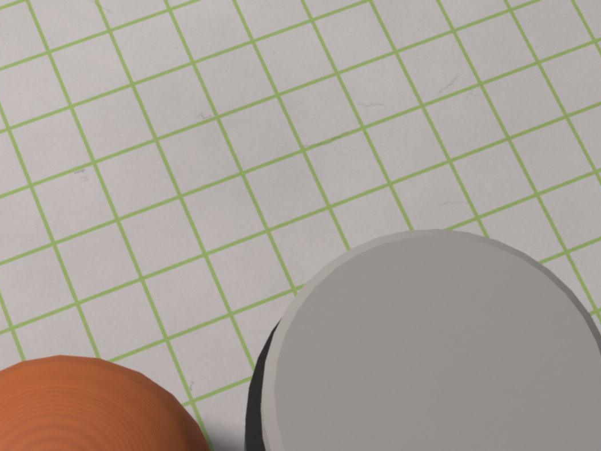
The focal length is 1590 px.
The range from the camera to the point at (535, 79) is 42.7 centimetres.
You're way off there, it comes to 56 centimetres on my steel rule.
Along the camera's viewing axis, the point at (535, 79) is 56 centimetres out.
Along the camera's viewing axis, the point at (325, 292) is 35.5 centimetres out.
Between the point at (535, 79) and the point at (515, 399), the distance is 23.3 centimetres.
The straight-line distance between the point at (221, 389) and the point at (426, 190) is 9.9 centimetres.
